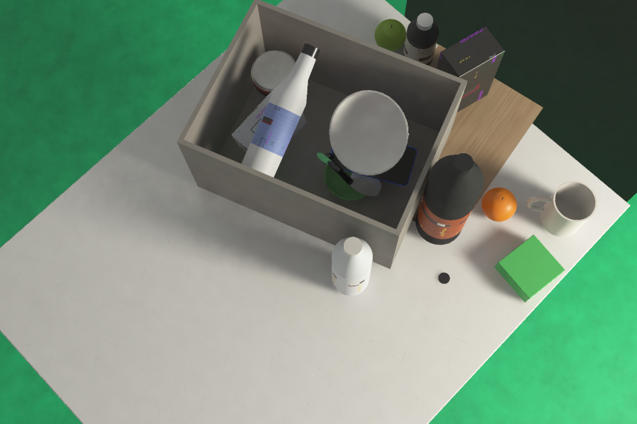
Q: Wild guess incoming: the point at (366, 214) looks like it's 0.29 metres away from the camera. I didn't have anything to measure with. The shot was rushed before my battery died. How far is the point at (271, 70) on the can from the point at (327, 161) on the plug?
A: 0.21 metres
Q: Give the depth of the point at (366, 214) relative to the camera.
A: 1.55 metres
